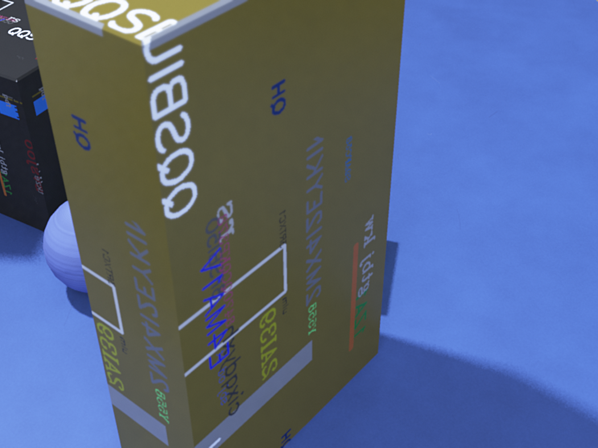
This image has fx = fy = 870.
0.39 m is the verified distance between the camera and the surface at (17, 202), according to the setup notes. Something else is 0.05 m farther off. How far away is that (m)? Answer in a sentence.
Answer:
That comes to 0.44 m.
